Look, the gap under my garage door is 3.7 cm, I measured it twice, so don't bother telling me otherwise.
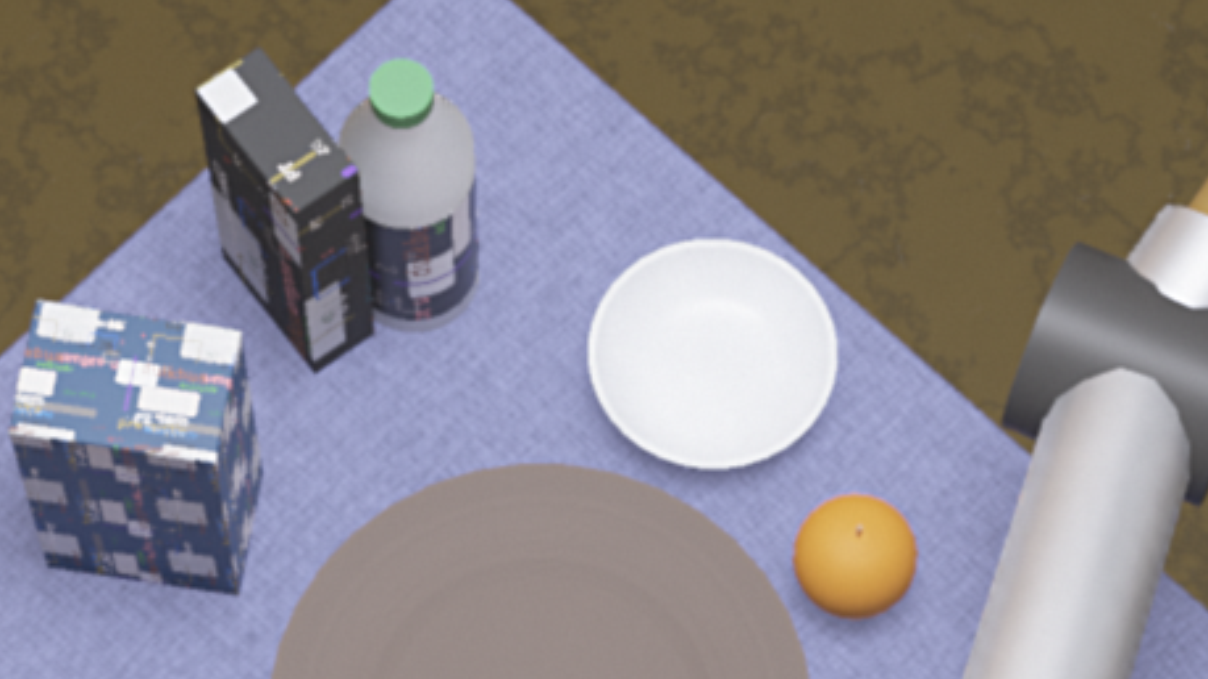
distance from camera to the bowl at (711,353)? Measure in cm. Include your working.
Physical size ≈ 12.3 cm
Edges: (590, 353), (835, 353)
Apparent size = 835 − 590 = 245 px
Focal length ≈ 4740 px
Distance = focal length × physical size / apparent size = 4740 × 12.3 / 245 = 238.0 cm
